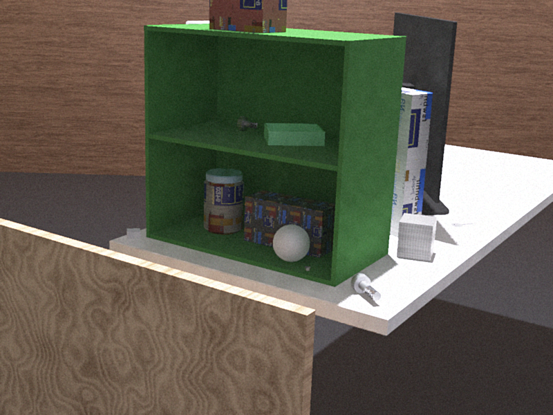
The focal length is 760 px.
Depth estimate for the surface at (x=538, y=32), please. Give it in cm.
464.2

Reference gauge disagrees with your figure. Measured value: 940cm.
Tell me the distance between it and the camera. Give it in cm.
940

